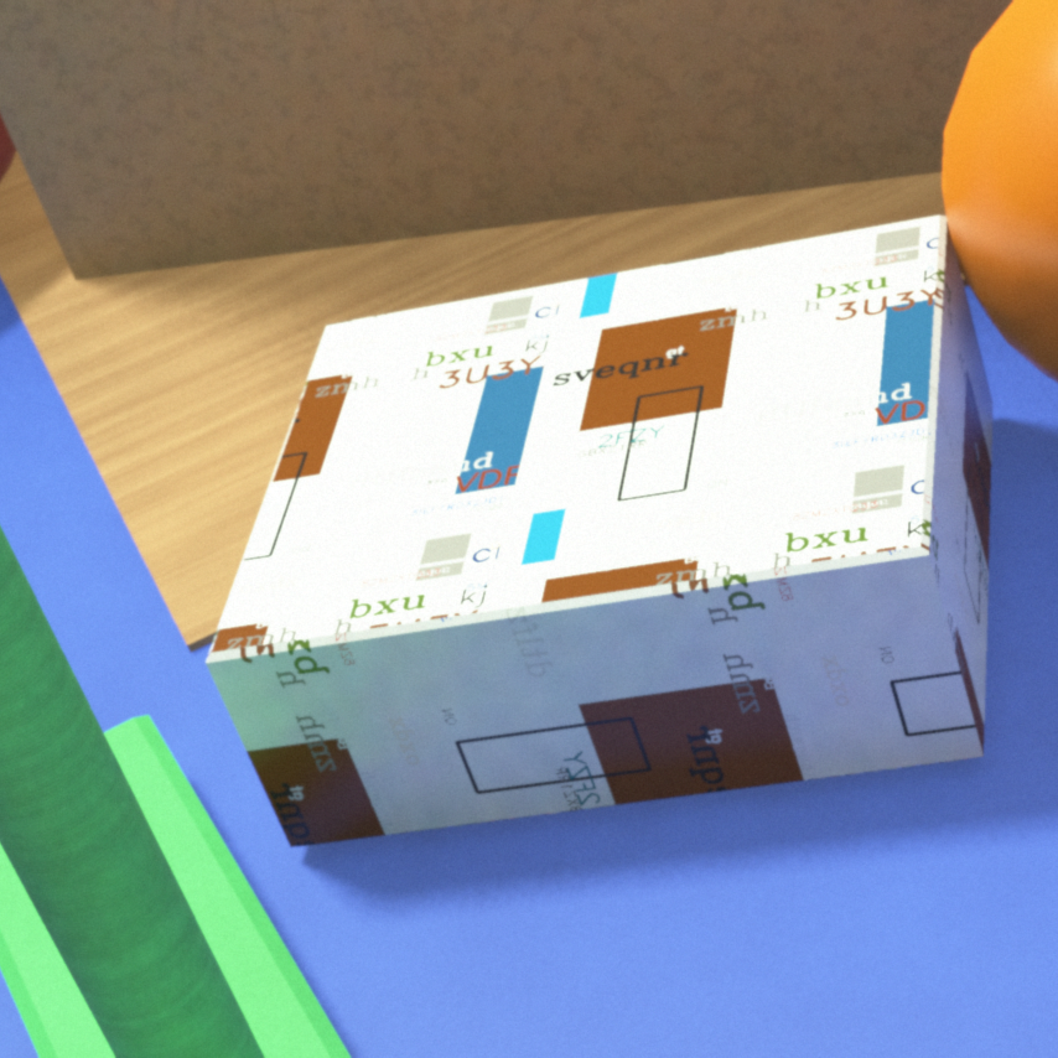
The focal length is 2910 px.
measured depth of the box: 33.7 cm
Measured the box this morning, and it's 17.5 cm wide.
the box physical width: 17.5 cm
